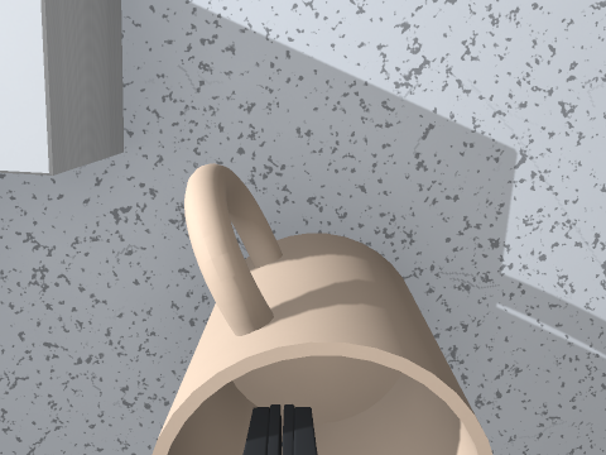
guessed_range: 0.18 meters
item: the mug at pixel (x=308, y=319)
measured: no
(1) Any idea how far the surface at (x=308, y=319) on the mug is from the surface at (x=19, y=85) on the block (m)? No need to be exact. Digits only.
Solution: 0.09
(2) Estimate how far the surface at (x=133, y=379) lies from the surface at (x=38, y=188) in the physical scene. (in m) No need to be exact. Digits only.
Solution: 0.08
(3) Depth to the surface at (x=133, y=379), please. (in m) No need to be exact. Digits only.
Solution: 0.22
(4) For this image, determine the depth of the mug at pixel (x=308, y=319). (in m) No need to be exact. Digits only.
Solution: 0.13
